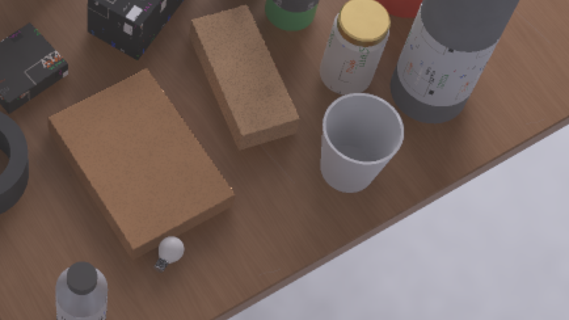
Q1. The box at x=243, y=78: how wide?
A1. 0.08 m

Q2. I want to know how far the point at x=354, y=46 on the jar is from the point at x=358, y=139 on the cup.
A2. 0.11 m

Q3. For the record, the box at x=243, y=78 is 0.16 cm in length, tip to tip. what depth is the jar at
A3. 1.46 m

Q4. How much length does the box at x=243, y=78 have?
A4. It looks closer to 0.16 m, so I'd double-check that 0.16 cm.

